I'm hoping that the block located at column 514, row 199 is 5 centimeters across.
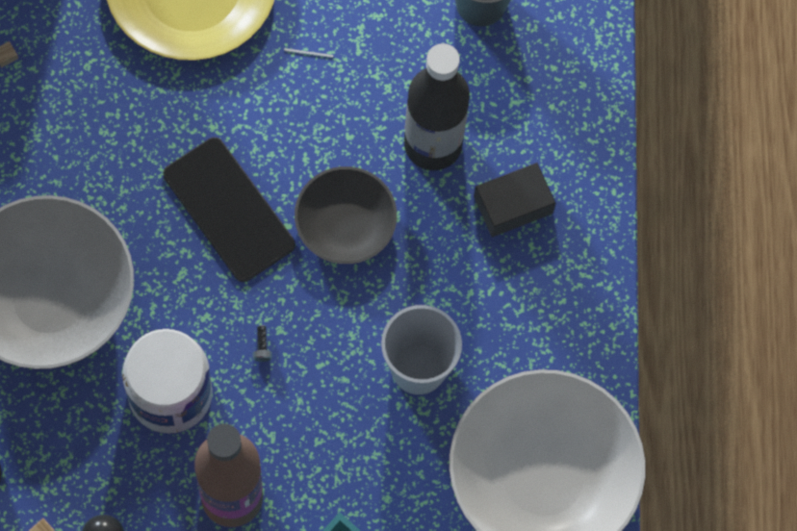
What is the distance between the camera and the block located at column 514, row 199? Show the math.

True span: about 7.3 cm
Opposite edges: (480, 212), (548, 186)
Span in the image = sqrt((548 - 480)^2 + (212 - 186)^2) = 73 px
Focal length: about 2630 px
Depth = focal length * true span / span in the image = 2630 * 7.3 / 73 = 263.0 cm
